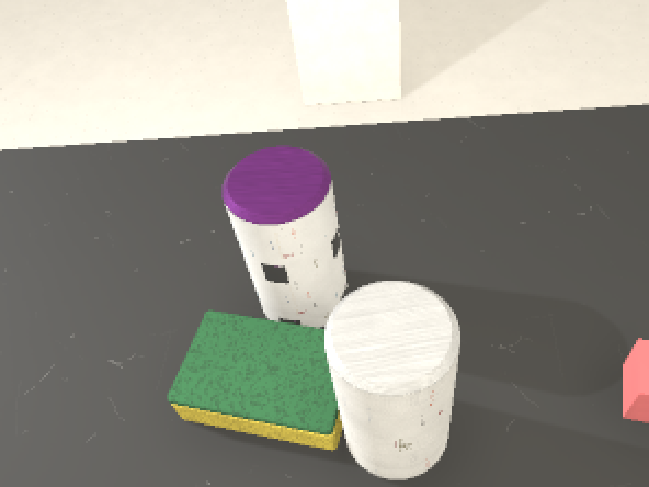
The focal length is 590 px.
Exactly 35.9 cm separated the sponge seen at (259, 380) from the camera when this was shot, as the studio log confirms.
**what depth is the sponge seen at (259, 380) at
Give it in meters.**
0.359

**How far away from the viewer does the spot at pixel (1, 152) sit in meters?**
0.594

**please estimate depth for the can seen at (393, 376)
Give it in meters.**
0.253

